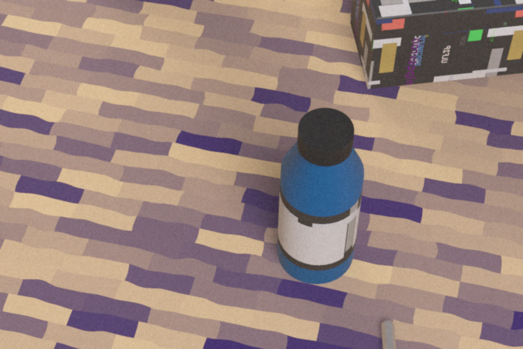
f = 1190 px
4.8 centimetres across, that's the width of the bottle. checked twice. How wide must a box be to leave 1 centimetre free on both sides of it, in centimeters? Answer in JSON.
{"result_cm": 6.8}
